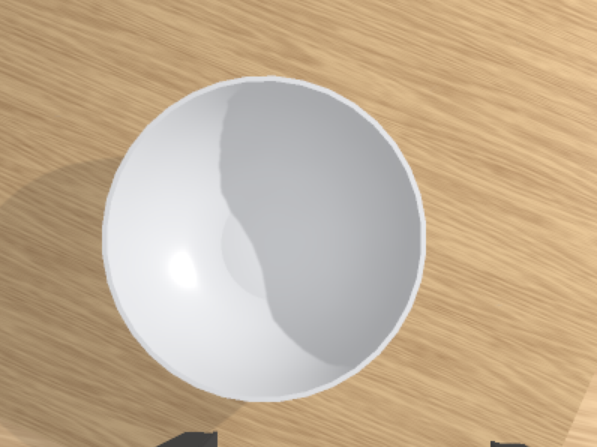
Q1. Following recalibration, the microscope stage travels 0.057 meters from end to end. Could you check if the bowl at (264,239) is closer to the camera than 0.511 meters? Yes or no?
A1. yes

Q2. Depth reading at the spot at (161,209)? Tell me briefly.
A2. Maybe 0.354 meters.

